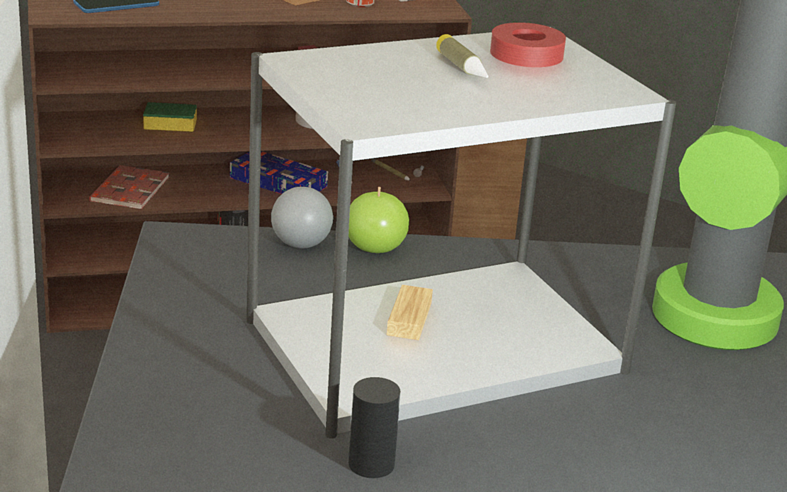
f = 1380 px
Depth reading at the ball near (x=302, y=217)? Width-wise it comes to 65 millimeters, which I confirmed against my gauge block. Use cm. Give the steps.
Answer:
Real size ≈ 6.5 cm (your figure)
Edge pixels: (280, 195), (323, 238)
Apparent size = √((323 − 280)² + (238 − 195)²) = 61 px
Distance = focal length × real size ÷ apparent size = 1380 × 6.5 ÷ 61 = 147.0 cm
